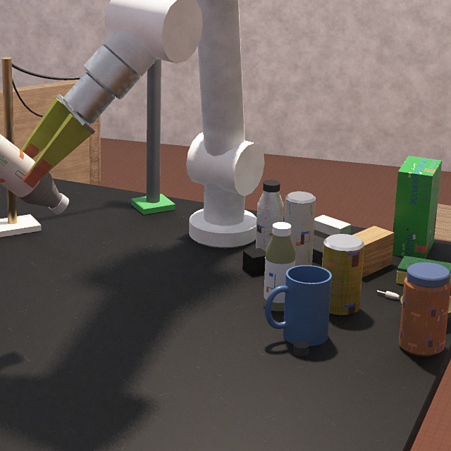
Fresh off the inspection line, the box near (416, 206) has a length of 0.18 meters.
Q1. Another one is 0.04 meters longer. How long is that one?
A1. Going by the figure you gave, it's 0.22 meters.

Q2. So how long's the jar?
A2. 0.15 meters.

